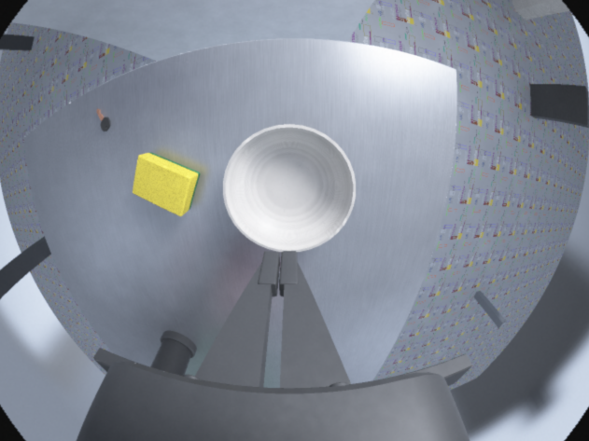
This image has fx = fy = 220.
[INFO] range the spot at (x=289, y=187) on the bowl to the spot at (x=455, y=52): 1496mm
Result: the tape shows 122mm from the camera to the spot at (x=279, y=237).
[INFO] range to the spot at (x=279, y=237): 122mm
